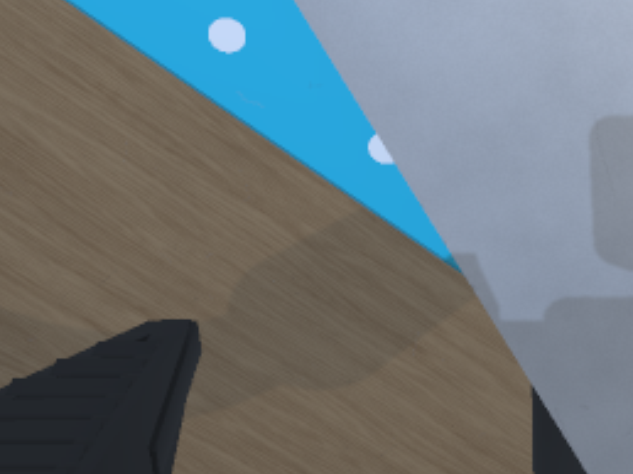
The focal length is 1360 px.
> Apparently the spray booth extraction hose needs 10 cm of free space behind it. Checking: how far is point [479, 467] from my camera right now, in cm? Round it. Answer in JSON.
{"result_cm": 122}
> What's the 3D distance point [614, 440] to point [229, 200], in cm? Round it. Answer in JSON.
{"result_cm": 74}
